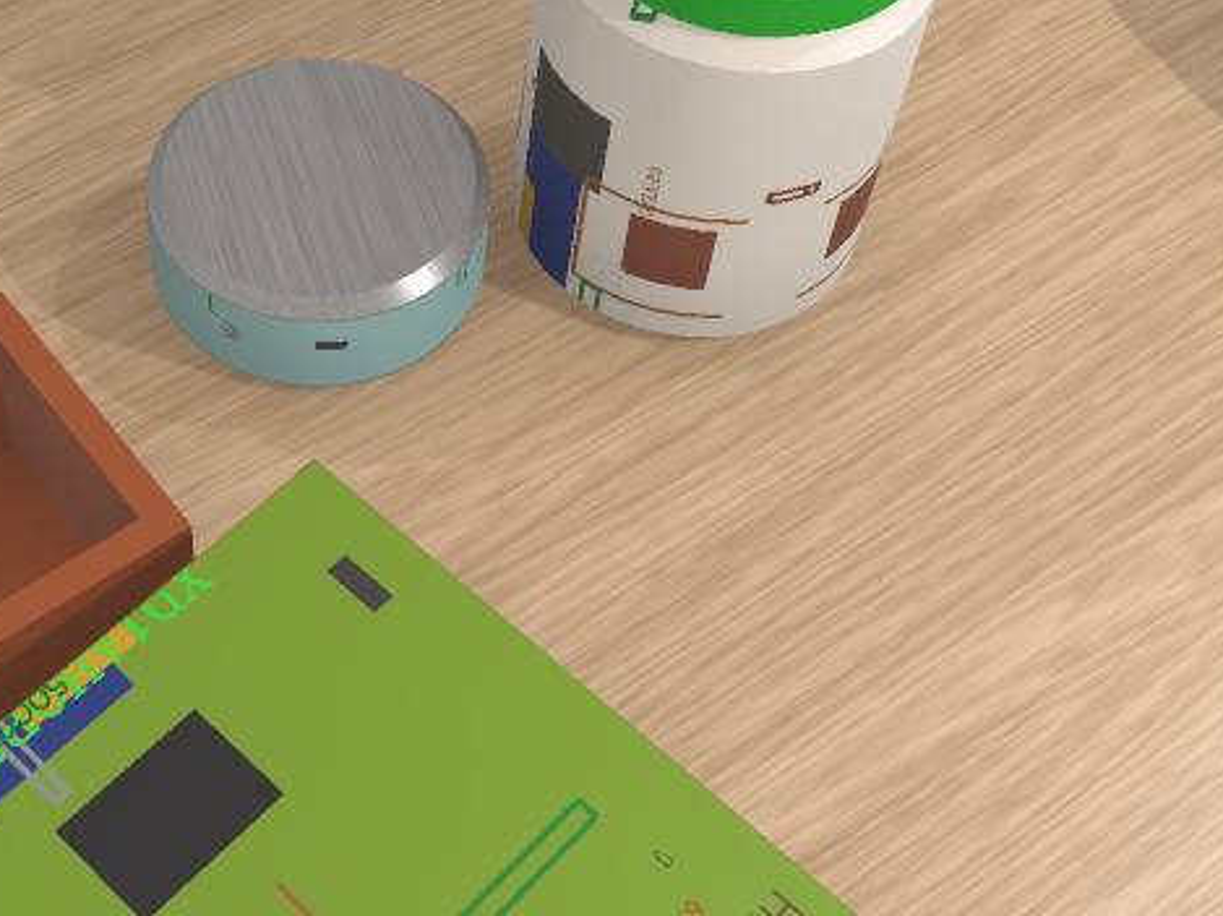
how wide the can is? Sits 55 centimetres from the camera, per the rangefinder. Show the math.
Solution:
Depth: about 55.0 cm, as given
Endpoints: (149, 223), (486, 223)
Size in pixels = 486 - 149 = 337 px
Focal length: about 2140 px
Actual size = depth * size in pixels / focal length = 55.0 * 337 / 2140 = 8.7 cm
